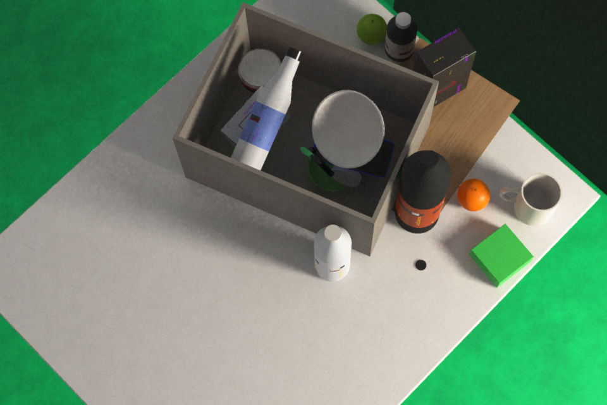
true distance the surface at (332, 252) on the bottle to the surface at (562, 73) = 3.1 ft
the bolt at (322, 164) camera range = 7.5 ft
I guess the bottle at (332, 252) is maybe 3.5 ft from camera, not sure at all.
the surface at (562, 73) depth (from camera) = 9.4 ft
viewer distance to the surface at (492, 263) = 7.7 ft
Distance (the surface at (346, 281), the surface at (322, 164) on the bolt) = 0.8 ft
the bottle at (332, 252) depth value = 7.2 ft
